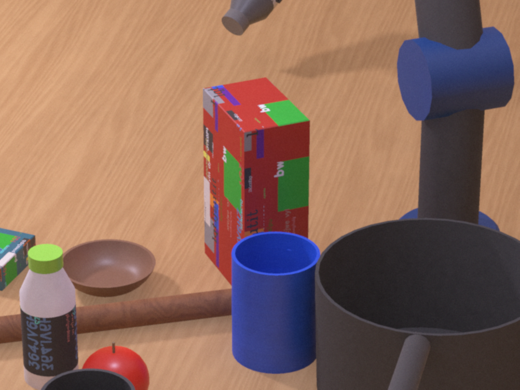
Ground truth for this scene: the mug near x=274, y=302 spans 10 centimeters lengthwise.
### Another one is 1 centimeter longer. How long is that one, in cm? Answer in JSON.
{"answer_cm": 11}

